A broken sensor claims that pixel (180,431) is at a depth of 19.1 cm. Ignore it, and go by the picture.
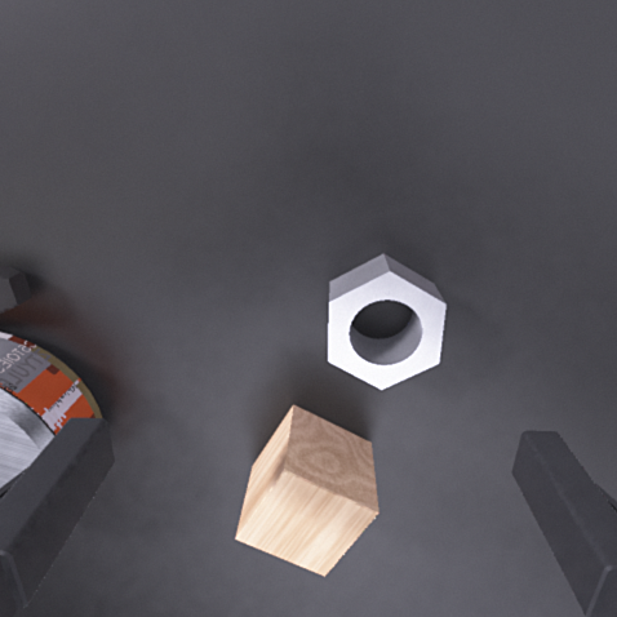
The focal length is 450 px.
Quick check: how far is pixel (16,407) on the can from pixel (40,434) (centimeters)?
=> ~1.2 cm
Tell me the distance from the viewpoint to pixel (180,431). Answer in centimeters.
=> ~19.8 cm
